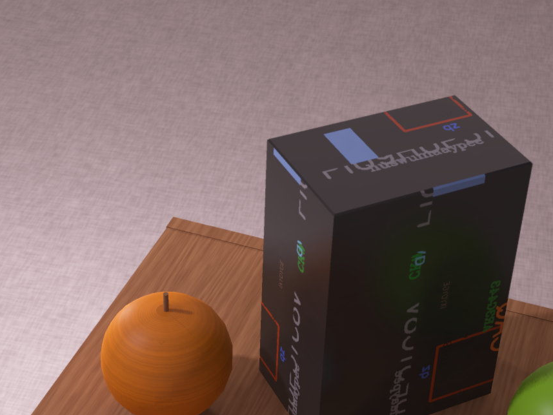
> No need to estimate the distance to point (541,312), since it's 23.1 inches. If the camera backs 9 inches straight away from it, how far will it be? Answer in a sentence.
It works out to 32.1 inches.
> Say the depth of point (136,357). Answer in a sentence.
The depth is 19.4 inches.
